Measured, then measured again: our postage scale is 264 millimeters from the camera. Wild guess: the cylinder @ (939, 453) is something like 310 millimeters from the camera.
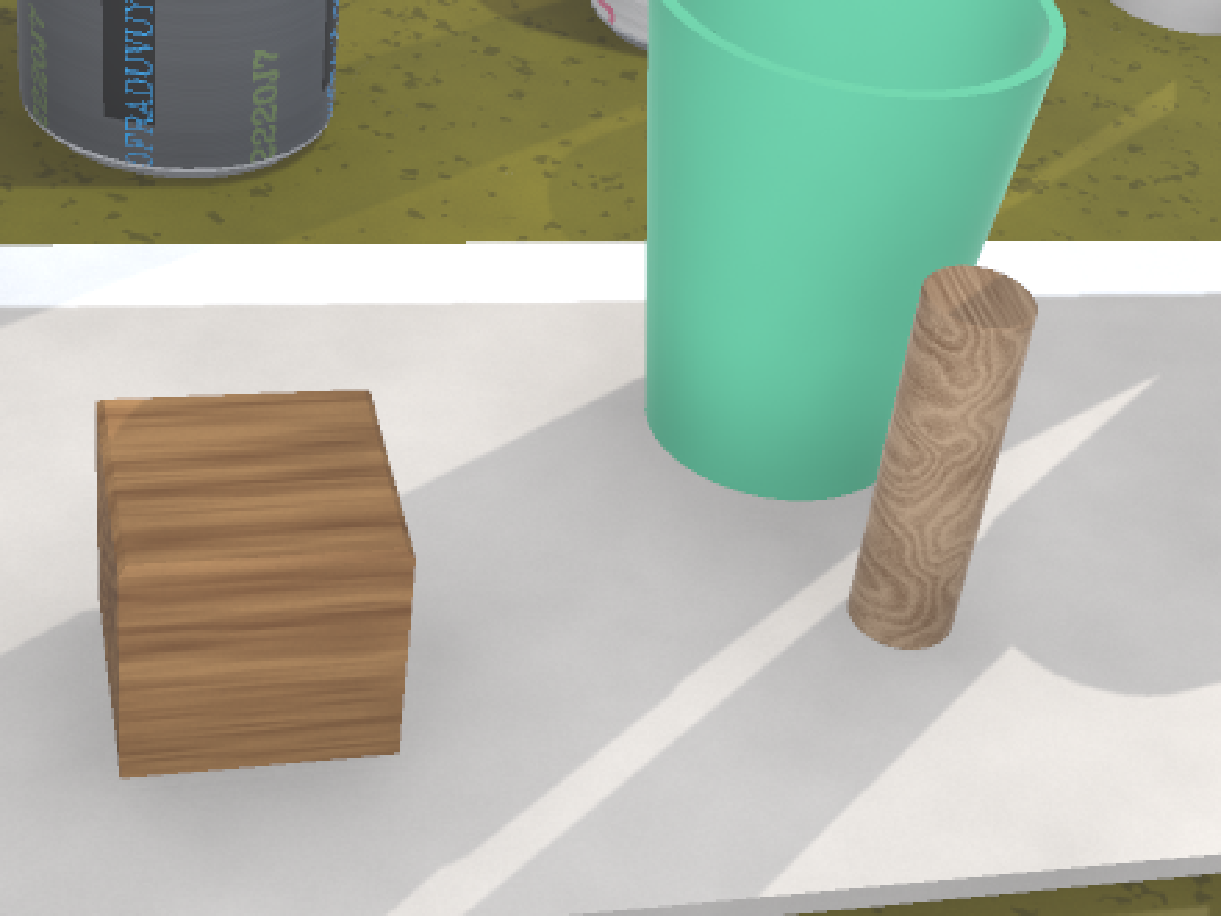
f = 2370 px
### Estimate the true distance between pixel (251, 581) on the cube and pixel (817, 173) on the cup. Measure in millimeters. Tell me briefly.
About 128 millimeters.

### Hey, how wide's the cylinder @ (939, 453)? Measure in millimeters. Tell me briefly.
Just about 21 millimeters.

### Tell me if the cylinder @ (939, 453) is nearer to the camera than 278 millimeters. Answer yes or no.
no

